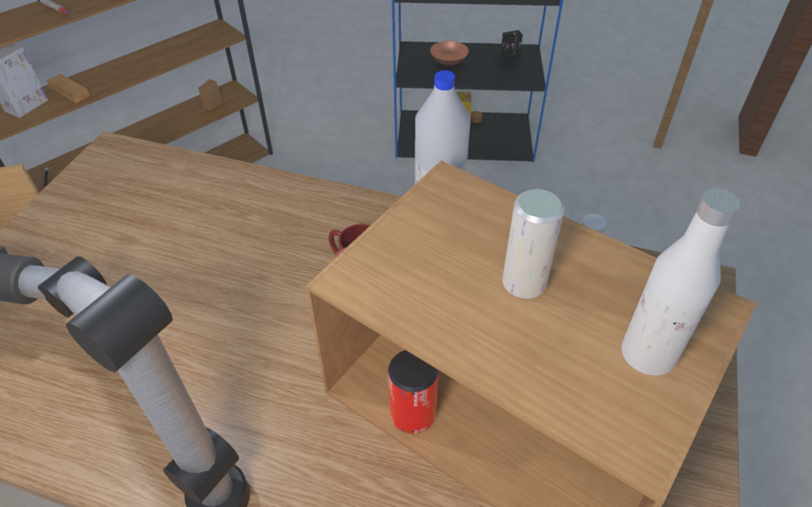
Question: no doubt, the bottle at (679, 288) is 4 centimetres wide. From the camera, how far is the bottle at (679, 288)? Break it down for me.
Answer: Real span = 4.0 cm (your figure)
Edge pixels: (654, 266), (712, 295)
Span in pixels = sqrt((712 - 654)^2 + (295 - 266)^2) = 65 px
Focal length: about 660 px
Distance from the camera = focal length * real span / span in pixels = 660 * 4.0 / 65 = 40.6 cm
